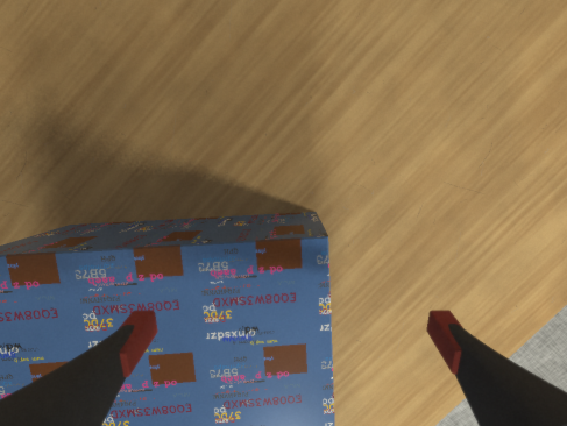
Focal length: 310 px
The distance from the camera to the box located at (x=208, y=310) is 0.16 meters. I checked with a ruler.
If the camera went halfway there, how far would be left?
That comes to 0.08 meters.
